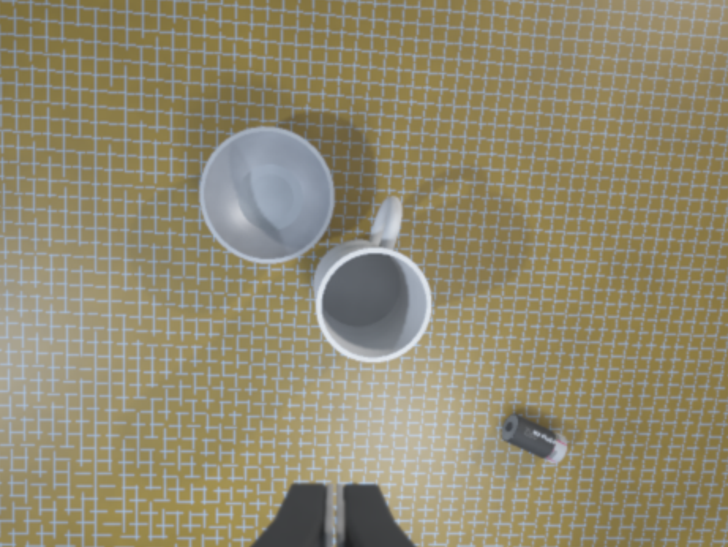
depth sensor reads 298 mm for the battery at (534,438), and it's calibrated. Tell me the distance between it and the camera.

298 mm

